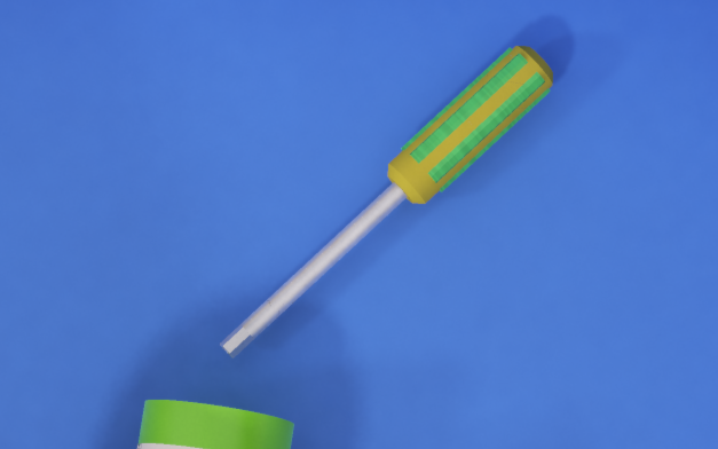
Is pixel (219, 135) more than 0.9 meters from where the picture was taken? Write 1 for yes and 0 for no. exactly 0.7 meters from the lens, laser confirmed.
0
